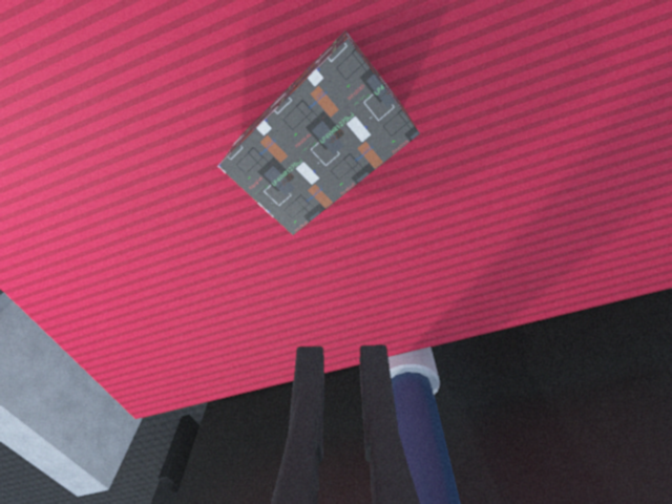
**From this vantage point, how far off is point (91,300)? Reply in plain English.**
51.3 cm or so.

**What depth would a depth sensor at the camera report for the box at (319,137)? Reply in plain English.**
Looks like 30.6 cm.

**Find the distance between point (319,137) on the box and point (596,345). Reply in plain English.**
approx 61.2 cm

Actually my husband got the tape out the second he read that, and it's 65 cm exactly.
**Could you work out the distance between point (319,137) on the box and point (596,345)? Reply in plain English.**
It comes to 65 cm.

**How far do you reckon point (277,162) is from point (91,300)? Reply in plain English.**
I get 38.3 cm.

